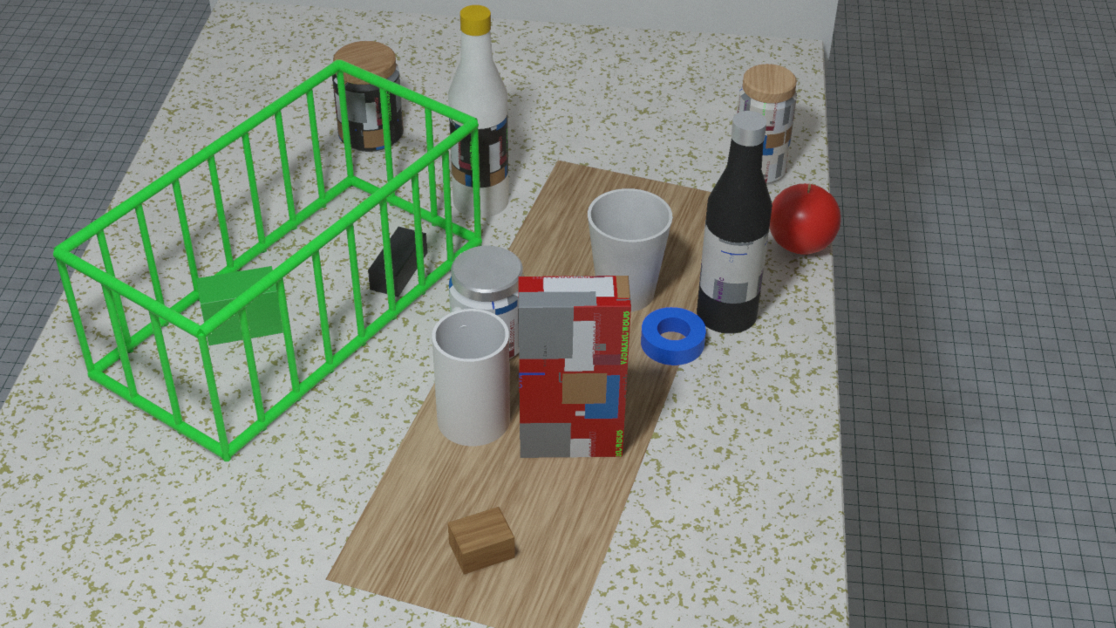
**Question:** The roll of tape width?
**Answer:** I'd estimate 0.06 metres.

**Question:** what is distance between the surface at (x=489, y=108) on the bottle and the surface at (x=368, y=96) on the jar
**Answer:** Close to 0.18 metres.

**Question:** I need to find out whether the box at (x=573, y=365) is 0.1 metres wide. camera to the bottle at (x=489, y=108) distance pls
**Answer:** Estimated at 1.49 metres.

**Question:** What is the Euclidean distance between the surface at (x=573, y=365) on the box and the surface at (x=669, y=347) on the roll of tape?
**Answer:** Somewhere around 0.18 metres.

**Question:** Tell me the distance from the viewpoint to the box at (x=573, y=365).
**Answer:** Estimated at 1.25 metres.

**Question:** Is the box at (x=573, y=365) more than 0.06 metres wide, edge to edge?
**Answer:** Yes

